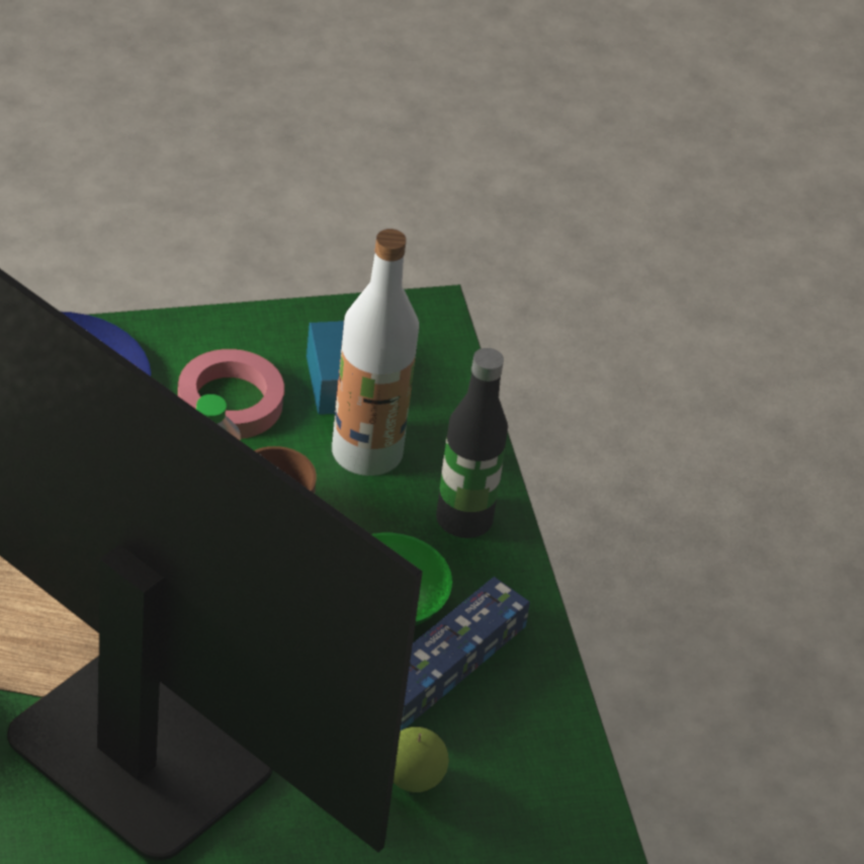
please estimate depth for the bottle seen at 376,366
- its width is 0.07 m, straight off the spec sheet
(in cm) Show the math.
Physical size: about 7.0 cm (given)
Opposite edges: (342, 347), (413, 356)
Apparent size = sqrt((413 - 342)^2 + (356 - 347)^2) = 72 px
Focal length: about 2830 px
Distance from the camera = focal length * physical size / apparent size = 2830 * 7.0 / 72 = 275.1 cm
